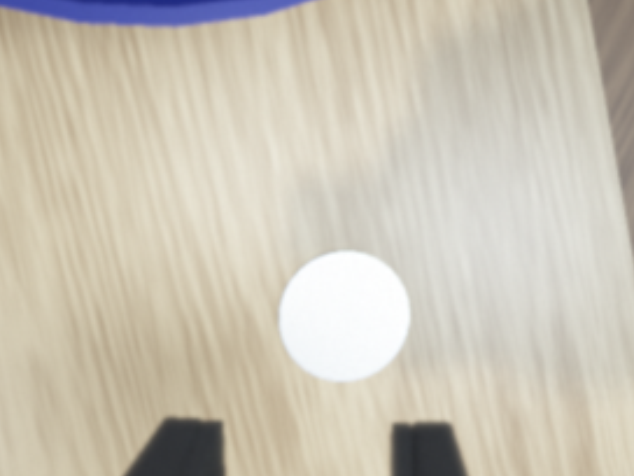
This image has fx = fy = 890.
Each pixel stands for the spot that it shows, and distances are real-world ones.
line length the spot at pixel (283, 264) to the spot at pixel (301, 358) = 18 mm
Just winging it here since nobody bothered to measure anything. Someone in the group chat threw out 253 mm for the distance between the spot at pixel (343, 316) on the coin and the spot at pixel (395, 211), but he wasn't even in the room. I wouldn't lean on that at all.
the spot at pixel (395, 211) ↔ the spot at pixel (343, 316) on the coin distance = 23 mm
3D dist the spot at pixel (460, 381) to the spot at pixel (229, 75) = 75 mm
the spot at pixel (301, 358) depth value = 171 mm
